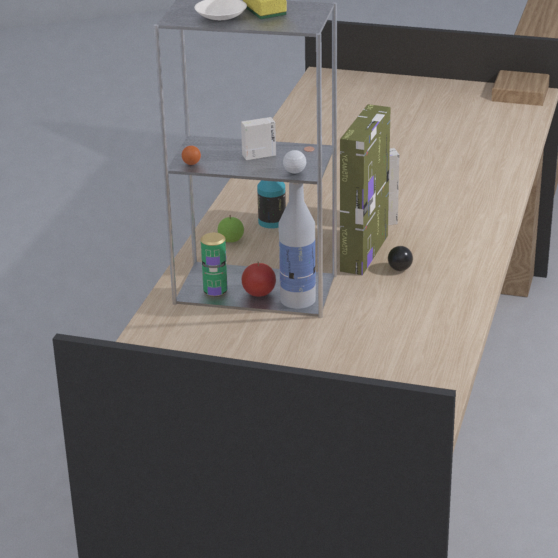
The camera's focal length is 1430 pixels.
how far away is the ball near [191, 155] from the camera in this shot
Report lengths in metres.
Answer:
I'd say 2.93m.
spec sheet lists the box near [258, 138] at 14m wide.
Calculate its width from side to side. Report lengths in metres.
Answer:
14m can't be right. It looks like about 0.07m.
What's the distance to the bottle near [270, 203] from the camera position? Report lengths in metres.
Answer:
About 3.36m.
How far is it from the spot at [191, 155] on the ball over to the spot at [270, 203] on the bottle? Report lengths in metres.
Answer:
Around 0.46m.
